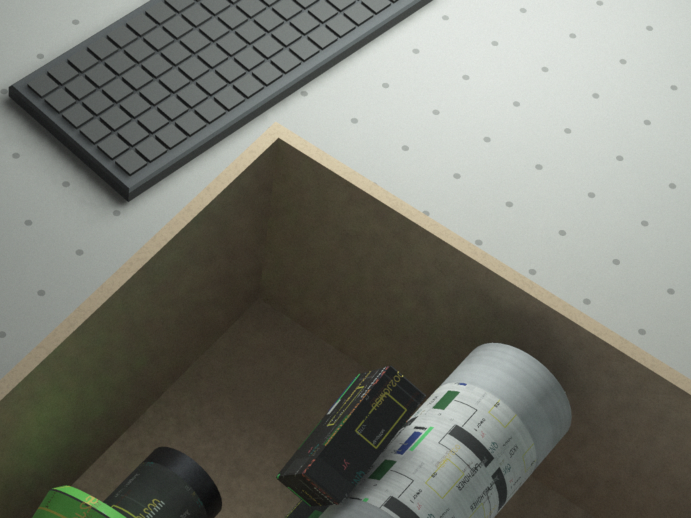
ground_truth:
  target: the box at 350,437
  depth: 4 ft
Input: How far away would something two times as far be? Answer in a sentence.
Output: Going by the figure you gave, it's 8 ft.
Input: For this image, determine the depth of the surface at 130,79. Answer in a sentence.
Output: The camera depth at the surface at 130,79 is 5.1 ft.
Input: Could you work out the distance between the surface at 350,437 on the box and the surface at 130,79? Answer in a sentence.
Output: In the real scene, the surface at 350,437 on the box and the surface at 130,79 are separated by 1.4 ft, point to point.
